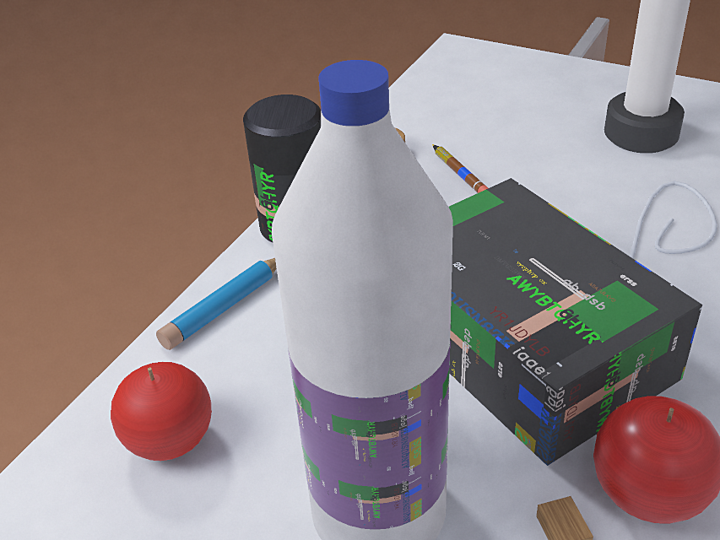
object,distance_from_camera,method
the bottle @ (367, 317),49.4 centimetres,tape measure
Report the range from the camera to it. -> 49.4 centimetres
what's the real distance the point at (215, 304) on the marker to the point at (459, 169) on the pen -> About 35 centimetres
